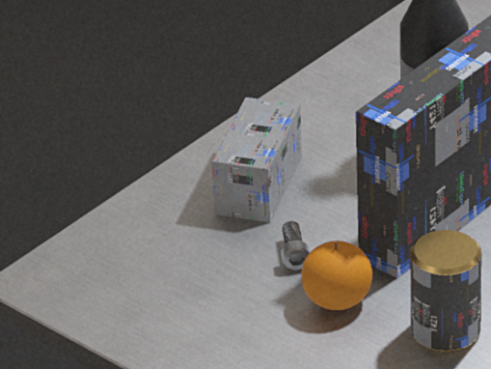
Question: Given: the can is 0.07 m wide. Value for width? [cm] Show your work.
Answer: Real size = 7.0 cm (from the question)
There's nothing to calculate: the width is 7.0 cm.
